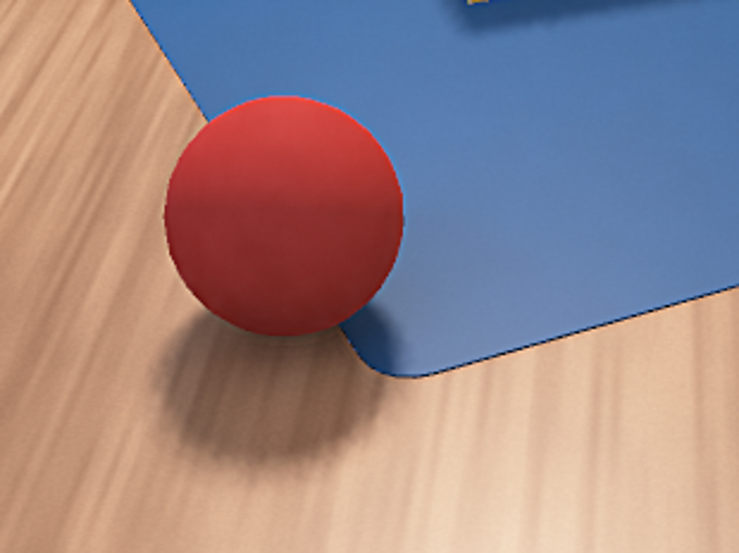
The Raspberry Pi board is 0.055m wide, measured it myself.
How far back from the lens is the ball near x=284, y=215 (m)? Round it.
0.29
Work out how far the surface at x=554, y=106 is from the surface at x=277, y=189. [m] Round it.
0.11
